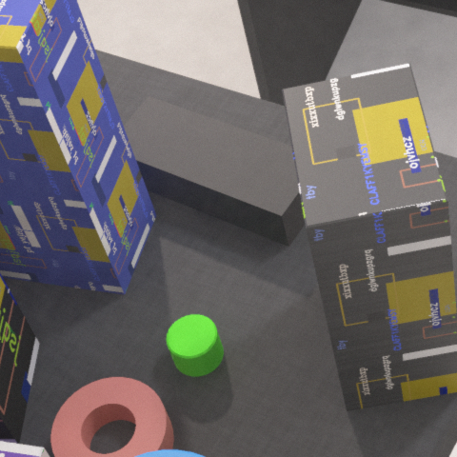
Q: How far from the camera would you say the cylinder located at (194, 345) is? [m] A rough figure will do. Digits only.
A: 0.71
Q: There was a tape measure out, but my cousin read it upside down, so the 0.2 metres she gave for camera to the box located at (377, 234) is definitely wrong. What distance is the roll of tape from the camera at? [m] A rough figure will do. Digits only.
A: 0.7
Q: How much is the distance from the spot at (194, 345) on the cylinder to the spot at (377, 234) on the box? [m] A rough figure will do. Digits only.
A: 0.18
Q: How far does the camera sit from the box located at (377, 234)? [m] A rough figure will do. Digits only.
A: 0.57
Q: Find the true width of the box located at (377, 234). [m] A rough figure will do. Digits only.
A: 0.06
